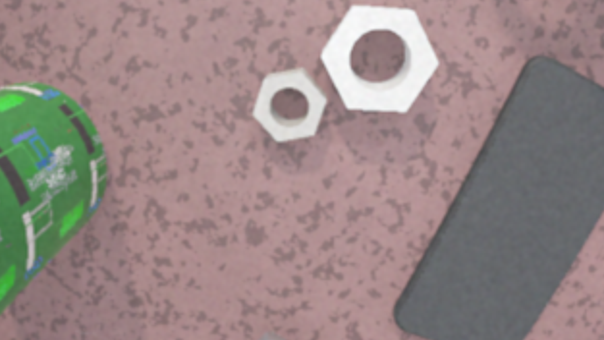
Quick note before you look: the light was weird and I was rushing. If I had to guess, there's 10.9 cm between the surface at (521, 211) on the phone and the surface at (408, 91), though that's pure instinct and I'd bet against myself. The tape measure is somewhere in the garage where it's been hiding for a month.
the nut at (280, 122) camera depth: 23.4 cm
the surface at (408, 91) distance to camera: 21.7 cm
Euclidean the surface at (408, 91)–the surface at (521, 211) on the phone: 7.9 cm
